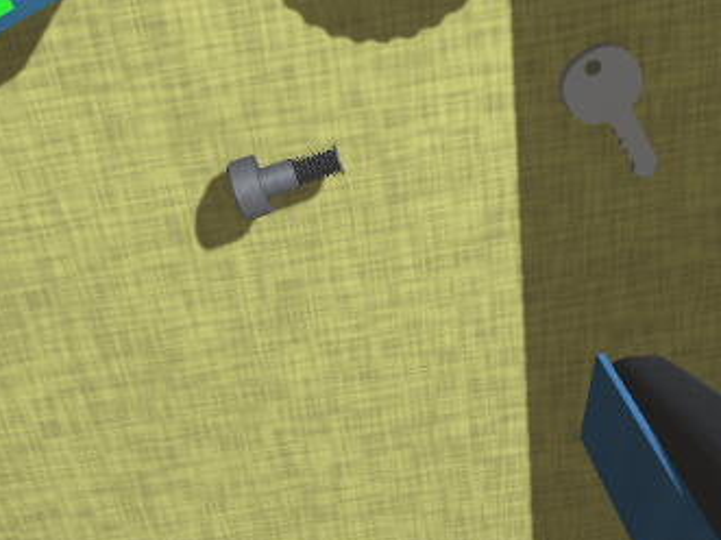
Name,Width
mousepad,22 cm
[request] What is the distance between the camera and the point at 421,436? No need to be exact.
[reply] In camera coordinates, the point at 421,436 has a depth of 27 cm.
